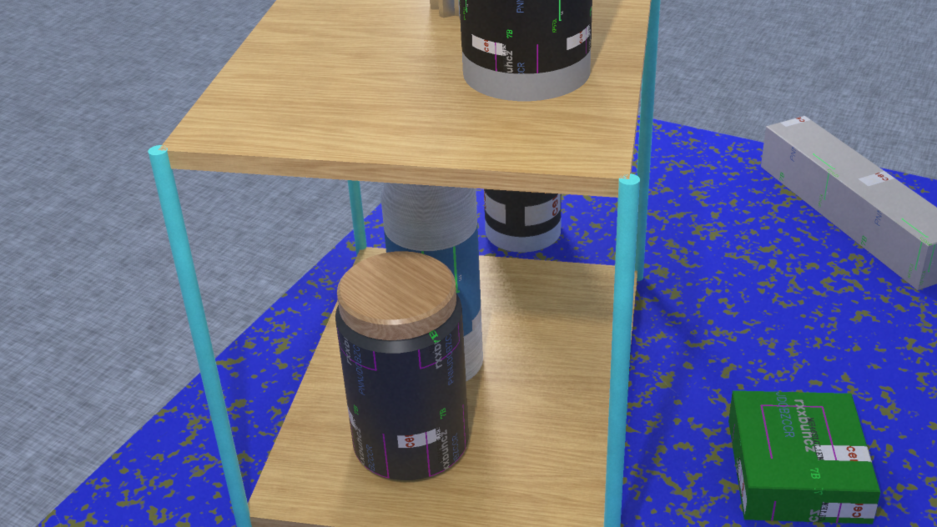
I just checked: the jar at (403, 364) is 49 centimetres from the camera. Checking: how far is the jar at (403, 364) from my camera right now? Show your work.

Depth = 49.0 cm, as given
No estimate is needed, so the answer is 49.0 cm.
